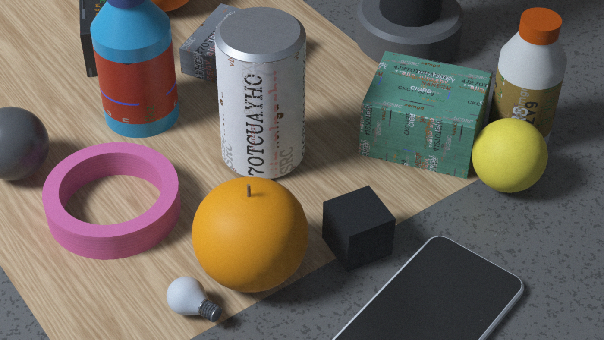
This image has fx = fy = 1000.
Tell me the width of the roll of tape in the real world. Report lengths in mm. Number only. 98
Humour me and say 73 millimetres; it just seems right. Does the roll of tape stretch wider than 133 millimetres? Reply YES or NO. NO
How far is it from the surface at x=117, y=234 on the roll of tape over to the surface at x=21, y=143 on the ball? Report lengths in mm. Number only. 108
